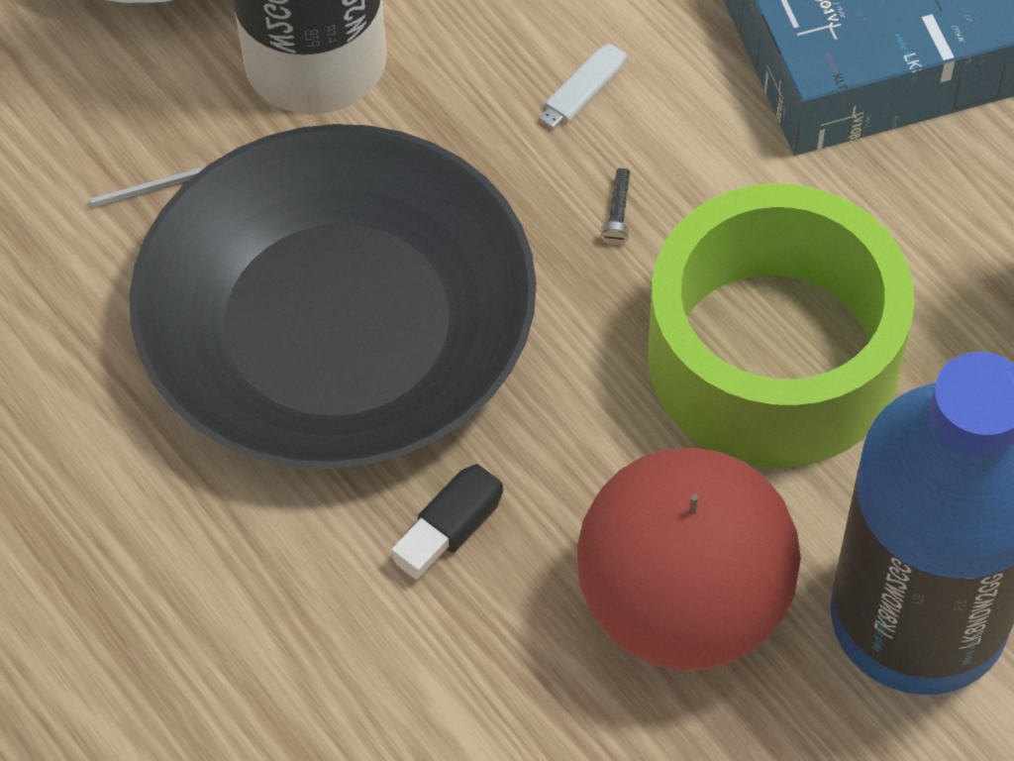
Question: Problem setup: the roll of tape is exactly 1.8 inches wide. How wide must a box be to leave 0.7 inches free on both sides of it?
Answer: Going by the figure you gave, it's 3.2 inches.

